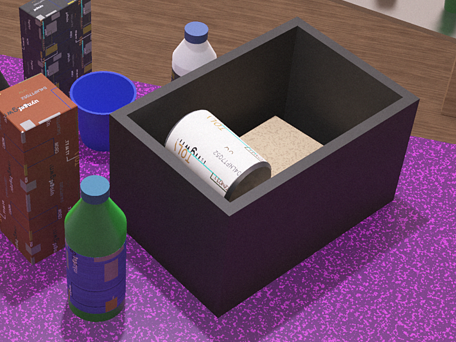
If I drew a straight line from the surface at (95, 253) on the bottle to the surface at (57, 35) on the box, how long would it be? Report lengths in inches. 13.9 inches
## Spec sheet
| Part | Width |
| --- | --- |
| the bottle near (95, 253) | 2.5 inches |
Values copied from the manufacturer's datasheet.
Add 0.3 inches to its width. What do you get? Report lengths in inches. 2.8 inches
